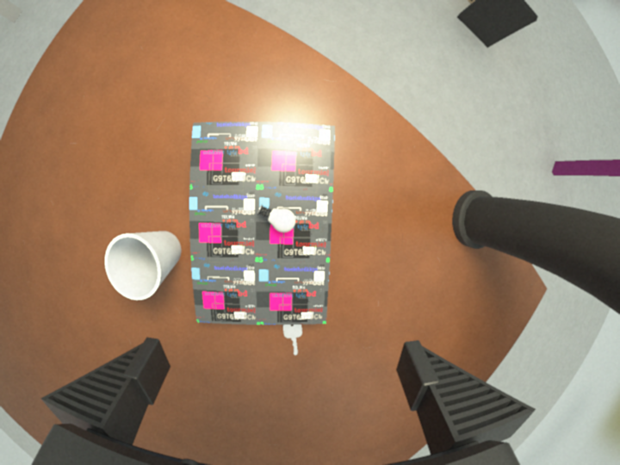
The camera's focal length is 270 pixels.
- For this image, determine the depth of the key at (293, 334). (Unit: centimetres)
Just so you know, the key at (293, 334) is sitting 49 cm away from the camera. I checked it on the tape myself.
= 49
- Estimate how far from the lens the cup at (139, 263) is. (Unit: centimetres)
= 39
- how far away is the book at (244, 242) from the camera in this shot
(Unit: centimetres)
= 42.4
